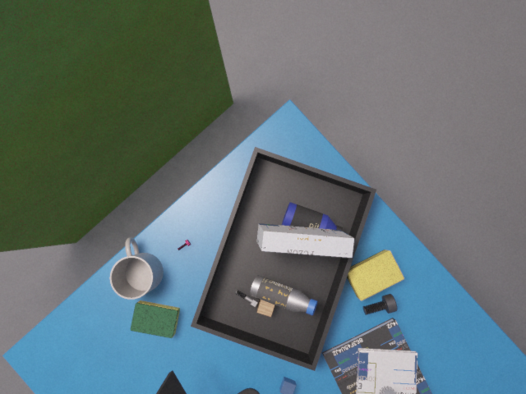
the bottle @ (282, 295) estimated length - 13.4 cm
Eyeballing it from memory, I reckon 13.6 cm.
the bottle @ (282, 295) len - 13.4 cm
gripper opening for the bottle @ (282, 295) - 4.2 cm
